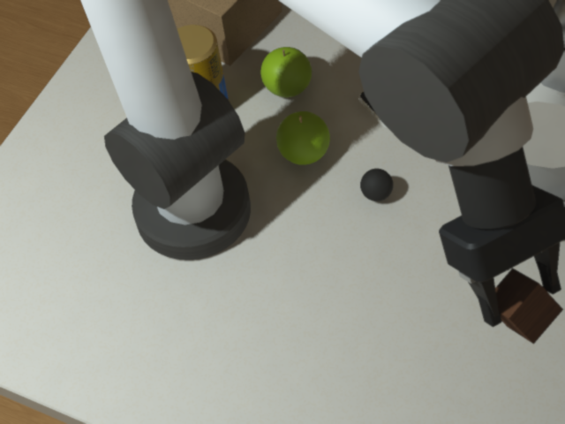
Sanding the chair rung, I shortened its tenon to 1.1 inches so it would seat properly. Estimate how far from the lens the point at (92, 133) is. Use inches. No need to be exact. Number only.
62
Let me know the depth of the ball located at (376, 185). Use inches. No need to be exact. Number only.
57
